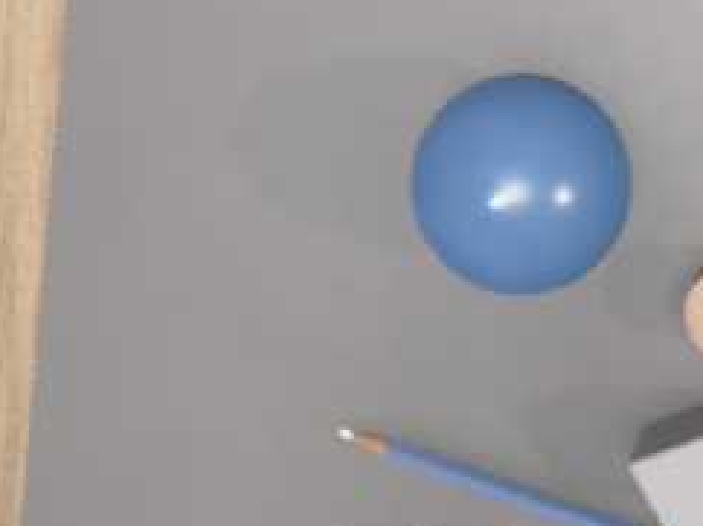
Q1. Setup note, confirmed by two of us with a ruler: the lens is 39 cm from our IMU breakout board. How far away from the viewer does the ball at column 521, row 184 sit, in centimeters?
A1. 26 cm

